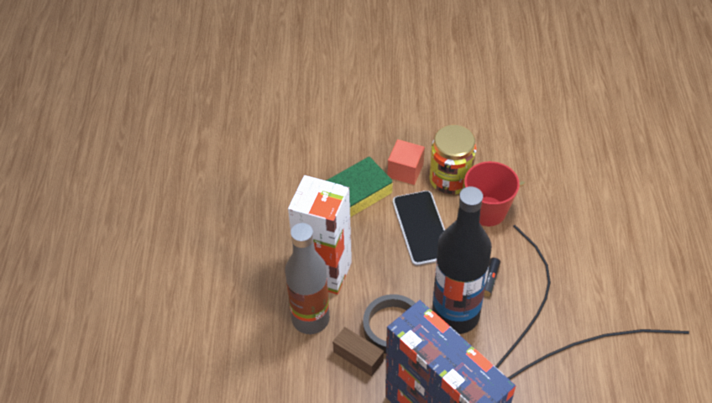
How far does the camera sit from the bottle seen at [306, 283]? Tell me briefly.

The depth of the bottle seen at [306, 283] is 137 centimetres.

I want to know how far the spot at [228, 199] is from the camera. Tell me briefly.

Relative to the camera, the spot at [228, 199] sits at a depth of 165 centimetres.

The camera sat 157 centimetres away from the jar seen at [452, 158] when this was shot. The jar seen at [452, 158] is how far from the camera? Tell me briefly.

Relative to the camera, the jar seen at [452, 158] sits at a depth of 157 centimetres.

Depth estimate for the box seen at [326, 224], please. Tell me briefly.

The camera is separated from the box seen at [326, 224] by 138 centimetres.

